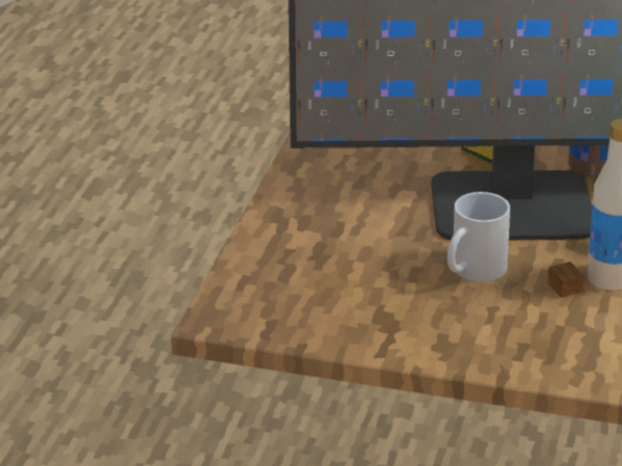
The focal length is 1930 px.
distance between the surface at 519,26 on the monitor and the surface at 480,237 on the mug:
0.28m
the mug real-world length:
0.12m
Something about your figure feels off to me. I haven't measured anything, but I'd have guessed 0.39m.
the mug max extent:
0.12m
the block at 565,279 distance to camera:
2.49m
